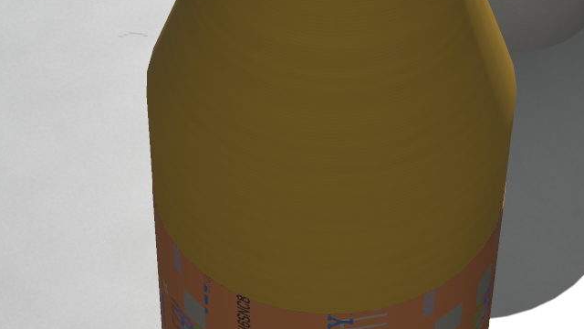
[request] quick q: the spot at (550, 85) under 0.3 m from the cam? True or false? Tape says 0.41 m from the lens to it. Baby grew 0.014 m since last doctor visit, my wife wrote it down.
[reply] false
